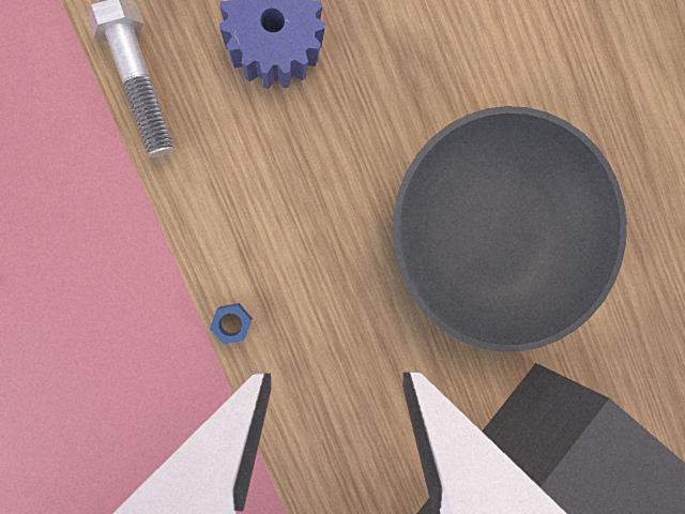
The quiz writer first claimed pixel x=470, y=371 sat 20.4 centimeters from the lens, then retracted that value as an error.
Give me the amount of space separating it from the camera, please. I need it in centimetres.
24.2

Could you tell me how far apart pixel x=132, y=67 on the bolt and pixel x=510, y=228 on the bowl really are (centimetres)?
18.2

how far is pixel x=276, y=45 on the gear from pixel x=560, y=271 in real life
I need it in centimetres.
16.4

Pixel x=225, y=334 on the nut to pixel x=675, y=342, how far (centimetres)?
22.5

